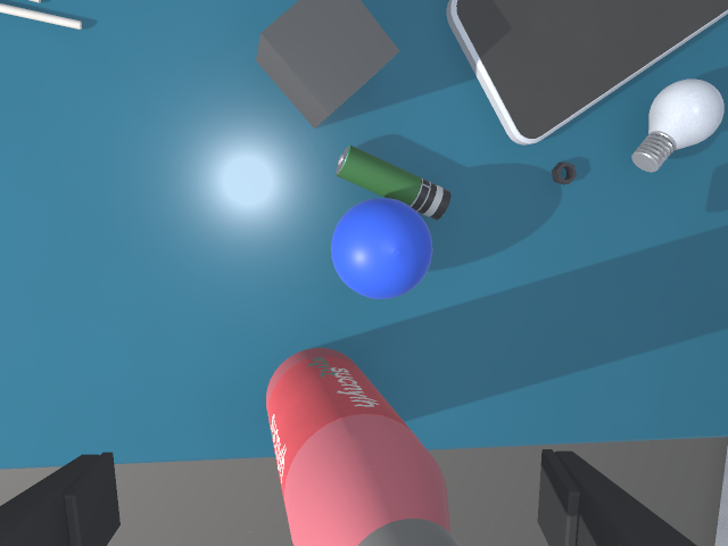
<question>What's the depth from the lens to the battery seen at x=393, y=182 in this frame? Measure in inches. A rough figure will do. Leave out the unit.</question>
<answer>9</answer>
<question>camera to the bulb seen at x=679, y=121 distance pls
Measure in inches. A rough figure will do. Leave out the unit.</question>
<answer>10</answer>
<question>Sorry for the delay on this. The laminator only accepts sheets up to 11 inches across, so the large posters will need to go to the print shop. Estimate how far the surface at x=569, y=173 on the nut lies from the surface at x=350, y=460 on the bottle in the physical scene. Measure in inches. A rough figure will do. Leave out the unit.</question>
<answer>7</answer>
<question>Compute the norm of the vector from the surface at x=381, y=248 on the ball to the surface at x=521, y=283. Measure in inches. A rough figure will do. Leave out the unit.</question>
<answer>4</answer>
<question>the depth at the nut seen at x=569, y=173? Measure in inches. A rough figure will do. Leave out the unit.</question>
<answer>10</answer>
